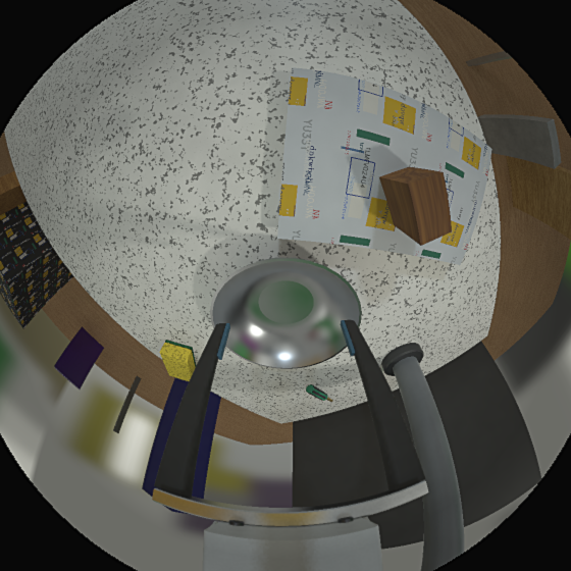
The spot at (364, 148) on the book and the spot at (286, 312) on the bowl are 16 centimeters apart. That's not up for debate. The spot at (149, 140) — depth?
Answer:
Approximately 10.6 centimeters
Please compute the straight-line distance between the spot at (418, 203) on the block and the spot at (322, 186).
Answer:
Approximately 6.1 centimeters
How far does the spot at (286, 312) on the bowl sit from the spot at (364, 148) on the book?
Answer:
16 centimeters
